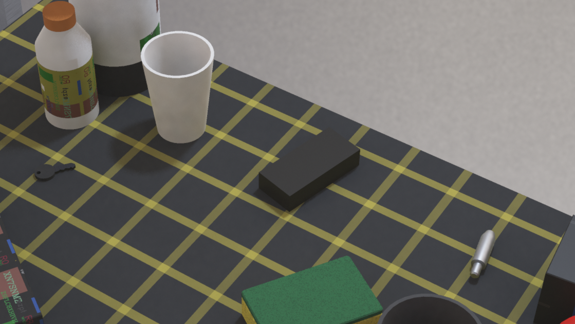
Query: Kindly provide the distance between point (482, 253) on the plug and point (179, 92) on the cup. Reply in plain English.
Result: approx 314 mm
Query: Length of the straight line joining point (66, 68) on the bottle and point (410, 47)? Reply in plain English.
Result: Approximately 1206 mm.
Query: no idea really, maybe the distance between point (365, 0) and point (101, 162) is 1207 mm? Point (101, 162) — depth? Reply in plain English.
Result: The camera is 1202 mm from point (101, 162).
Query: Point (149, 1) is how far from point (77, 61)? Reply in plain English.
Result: That's roughly 93 mm.
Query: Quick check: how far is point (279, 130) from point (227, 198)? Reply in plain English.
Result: The distance is about 105 mm.
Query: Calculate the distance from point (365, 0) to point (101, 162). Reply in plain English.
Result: approx 1275 mm
